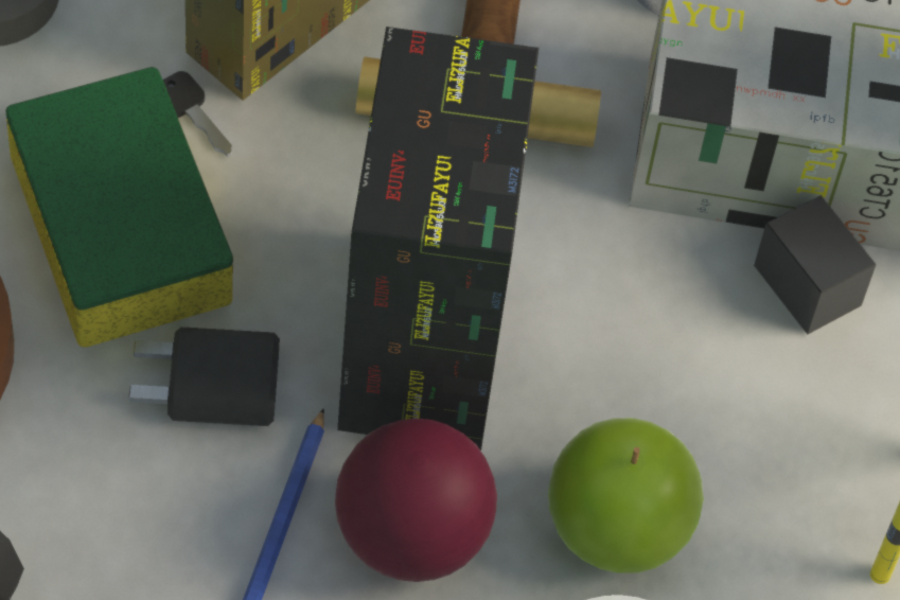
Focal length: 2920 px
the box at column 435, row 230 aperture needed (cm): 6.2
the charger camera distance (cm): 124.4
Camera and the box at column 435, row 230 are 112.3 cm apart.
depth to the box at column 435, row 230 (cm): 112.3
